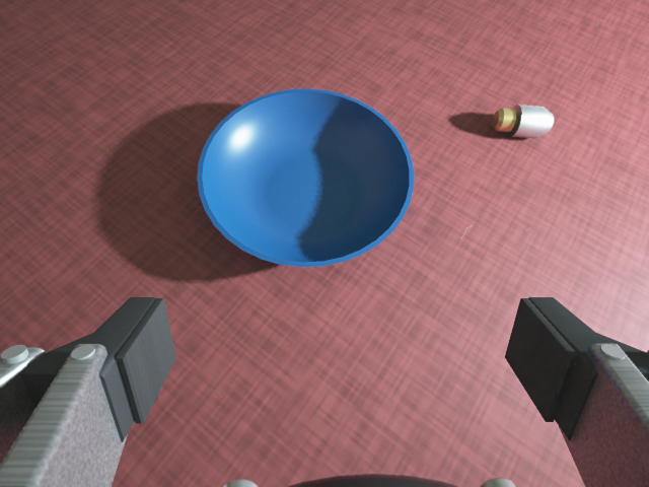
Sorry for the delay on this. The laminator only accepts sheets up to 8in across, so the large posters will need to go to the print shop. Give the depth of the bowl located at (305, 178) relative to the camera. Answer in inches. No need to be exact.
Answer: About 10in
